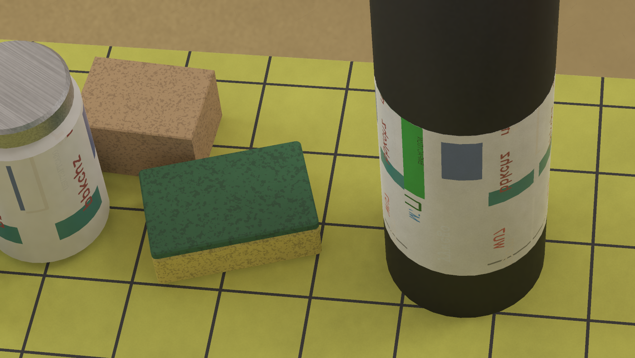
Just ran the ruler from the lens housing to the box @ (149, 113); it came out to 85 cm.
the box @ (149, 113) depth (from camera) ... 85 cm
